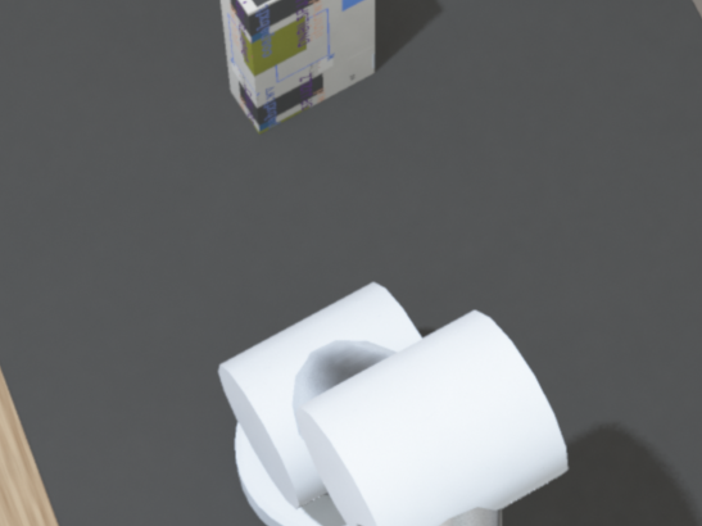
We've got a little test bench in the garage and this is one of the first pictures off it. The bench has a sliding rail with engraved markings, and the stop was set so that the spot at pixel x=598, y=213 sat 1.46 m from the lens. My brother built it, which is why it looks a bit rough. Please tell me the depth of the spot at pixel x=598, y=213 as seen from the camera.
The depth is 1.46 m.

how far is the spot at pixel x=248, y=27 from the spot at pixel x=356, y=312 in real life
0.19 m

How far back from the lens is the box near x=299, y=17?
Depth: 1.38 m.

